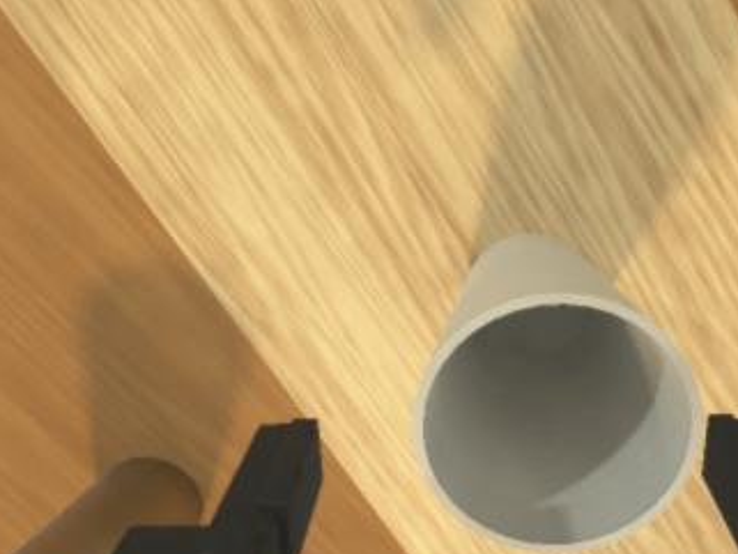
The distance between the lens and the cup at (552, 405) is 27 centimeters.
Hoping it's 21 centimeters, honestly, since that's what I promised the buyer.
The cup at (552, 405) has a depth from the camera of 27 centimeters.
